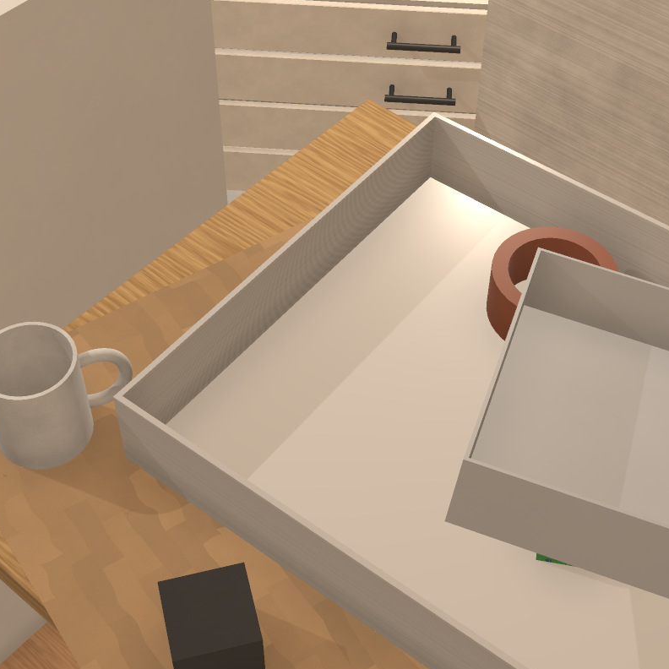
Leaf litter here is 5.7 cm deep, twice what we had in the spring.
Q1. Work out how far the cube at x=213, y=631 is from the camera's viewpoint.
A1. 80.8 cm.

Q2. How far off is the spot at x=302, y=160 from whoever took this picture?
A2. 118.2 cm.

